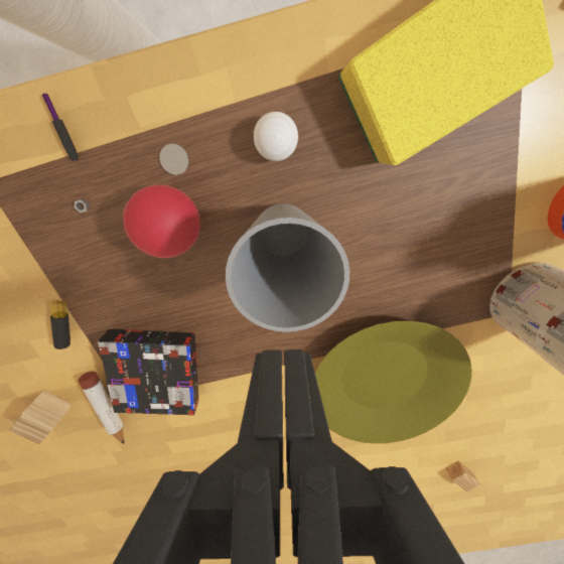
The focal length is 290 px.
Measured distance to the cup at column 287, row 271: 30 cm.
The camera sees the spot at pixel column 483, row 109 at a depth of 23.9 cm.
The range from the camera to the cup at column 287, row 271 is 30 cm.
